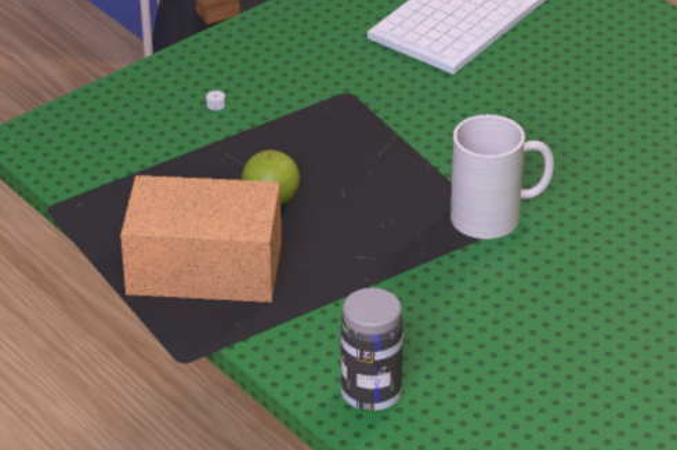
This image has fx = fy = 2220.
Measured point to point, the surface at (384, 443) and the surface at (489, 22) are 0.74 m apart.
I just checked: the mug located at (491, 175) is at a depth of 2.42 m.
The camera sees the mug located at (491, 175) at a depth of 2.42 m.
